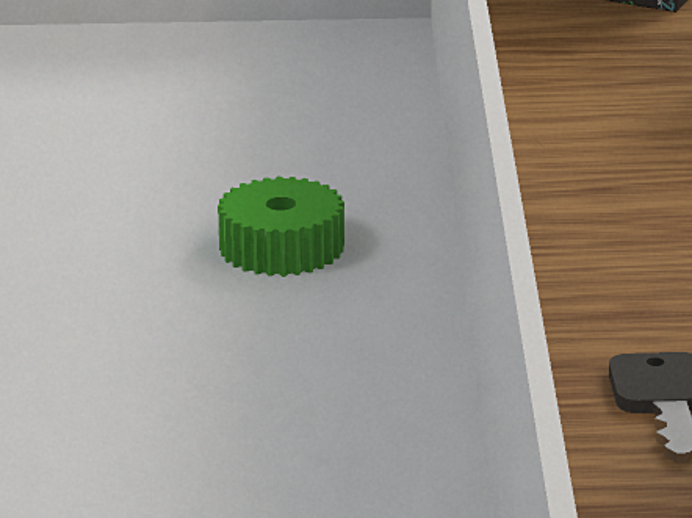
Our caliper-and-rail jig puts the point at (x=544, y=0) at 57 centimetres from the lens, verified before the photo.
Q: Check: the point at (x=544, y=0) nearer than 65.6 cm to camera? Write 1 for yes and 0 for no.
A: 1
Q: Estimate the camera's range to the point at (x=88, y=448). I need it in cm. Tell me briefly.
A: The point at (x=88, y=448) has a depth from the camera of 40.6 cm.
